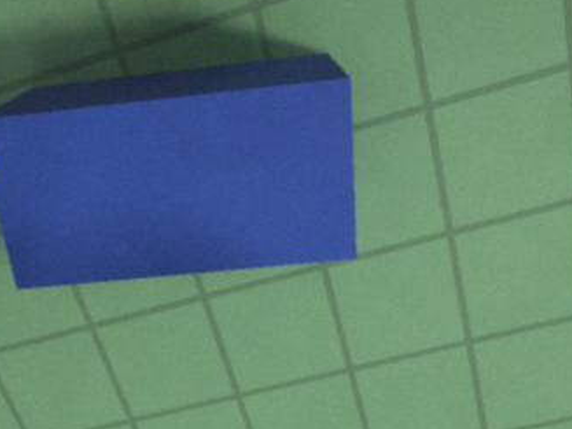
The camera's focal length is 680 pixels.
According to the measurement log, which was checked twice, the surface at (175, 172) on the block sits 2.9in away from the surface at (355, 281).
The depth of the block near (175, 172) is 5.3in.
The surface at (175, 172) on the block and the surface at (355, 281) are 2.9in apart.
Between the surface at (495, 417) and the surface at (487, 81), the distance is 3.9in.
